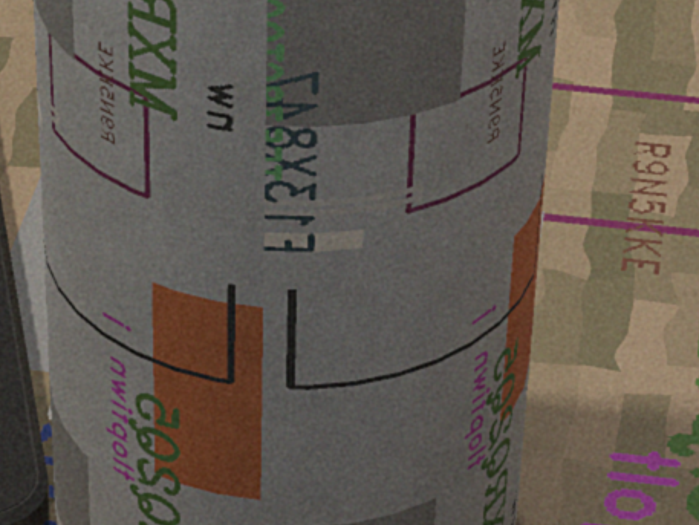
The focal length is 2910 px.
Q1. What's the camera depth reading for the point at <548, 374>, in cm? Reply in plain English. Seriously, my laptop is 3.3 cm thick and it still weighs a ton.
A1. Looks like 51.2 cm.

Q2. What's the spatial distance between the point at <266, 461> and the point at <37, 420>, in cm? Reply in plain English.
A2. It's about 7.8 cm.

